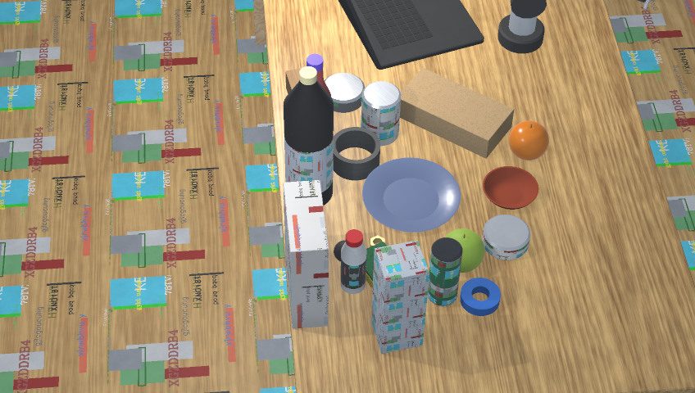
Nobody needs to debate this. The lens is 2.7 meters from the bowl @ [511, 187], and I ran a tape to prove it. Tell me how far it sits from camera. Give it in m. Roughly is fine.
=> 2.7
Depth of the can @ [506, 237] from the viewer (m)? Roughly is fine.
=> 2.6
